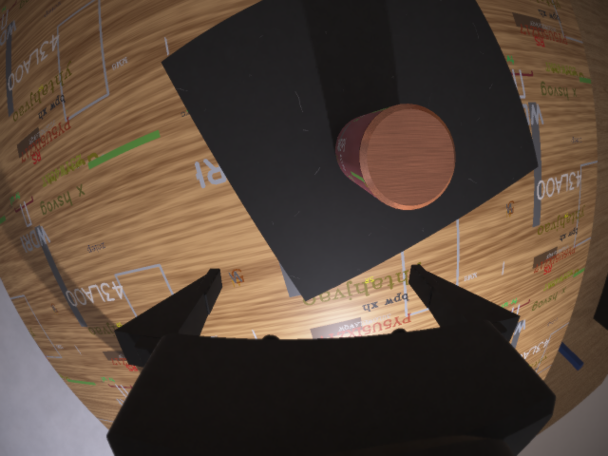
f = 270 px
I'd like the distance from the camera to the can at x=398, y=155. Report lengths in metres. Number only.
0.17

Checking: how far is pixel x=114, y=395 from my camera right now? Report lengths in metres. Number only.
0.39

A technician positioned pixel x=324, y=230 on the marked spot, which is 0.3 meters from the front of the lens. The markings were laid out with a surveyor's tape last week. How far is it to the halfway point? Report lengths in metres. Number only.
0.15

